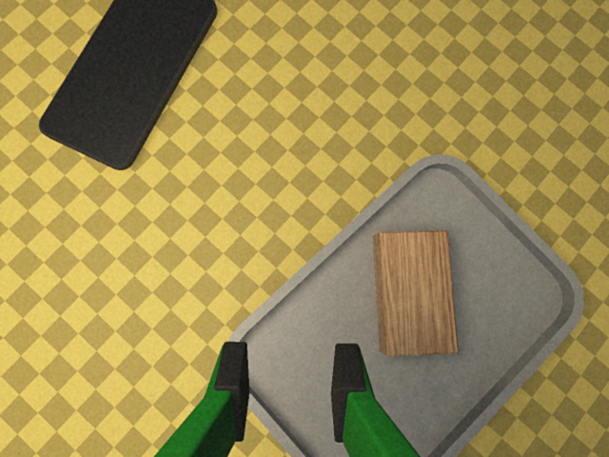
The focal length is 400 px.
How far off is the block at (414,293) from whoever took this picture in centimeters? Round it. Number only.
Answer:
26
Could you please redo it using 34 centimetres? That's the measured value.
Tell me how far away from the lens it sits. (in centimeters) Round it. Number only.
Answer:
34
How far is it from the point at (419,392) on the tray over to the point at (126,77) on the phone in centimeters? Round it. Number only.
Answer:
40
